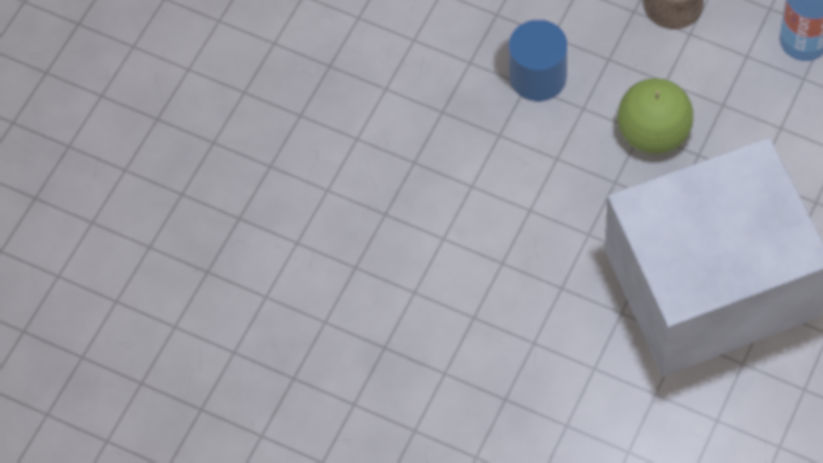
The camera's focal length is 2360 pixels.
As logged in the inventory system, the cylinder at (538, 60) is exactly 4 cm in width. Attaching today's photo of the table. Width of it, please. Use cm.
The stated value is 4cm.
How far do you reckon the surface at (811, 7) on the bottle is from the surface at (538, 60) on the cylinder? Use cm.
20cm
